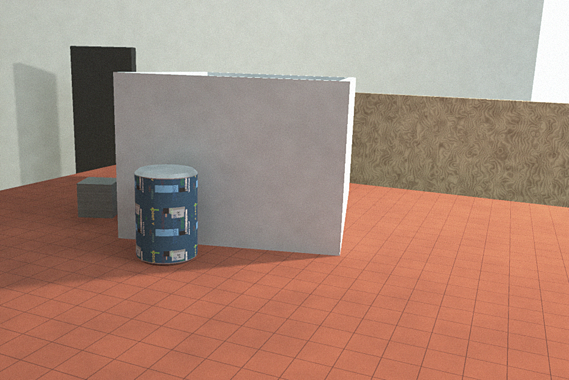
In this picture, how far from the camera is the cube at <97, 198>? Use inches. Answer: Close to 32.7 inches.
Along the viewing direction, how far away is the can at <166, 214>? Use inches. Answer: 24.9 inches or so.
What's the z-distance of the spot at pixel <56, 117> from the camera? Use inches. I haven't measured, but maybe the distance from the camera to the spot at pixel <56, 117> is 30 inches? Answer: Its depth is about 147.5 inches.
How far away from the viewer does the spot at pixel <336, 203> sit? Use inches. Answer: The camera is 27.3 inches from the spot at pixel <336, 203>.
